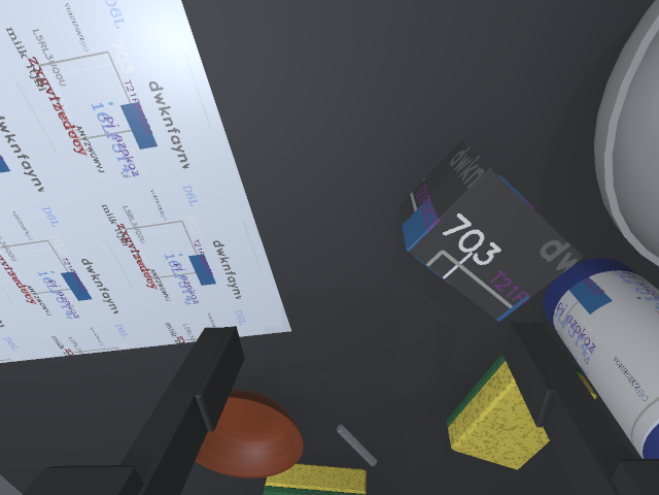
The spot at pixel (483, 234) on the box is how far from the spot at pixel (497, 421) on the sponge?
Estimated: 16.9 centimeters.
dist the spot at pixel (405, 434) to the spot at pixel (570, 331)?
About 17.2 centimeters apart.
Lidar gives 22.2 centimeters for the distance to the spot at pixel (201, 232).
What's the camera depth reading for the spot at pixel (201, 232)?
That's 22.2 centimeters.
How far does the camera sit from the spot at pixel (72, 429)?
The camera is 33.2 centimeters from the spot at pixel (72, 429).
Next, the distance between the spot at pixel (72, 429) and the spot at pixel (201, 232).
It comes to 24.9 centimeters.
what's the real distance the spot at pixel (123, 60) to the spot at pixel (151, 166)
5.2 centimeters
